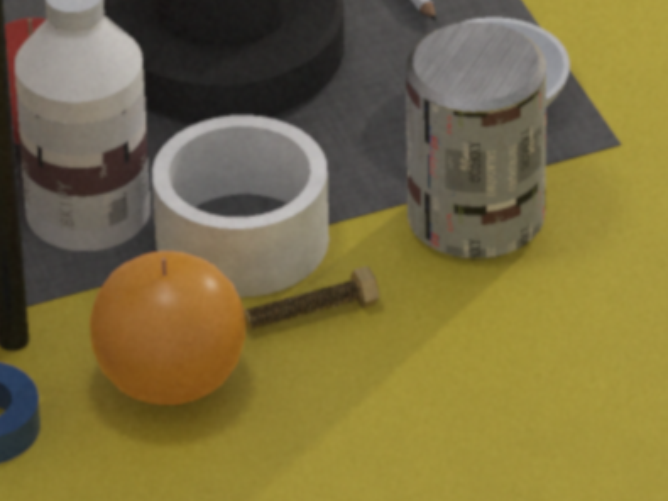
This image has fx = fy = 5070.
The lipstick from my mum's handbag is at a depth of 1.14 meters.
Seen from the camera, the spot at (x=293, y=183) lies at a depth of 2.74 meters.
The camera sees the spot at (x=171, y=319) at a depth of 2.59 meters.
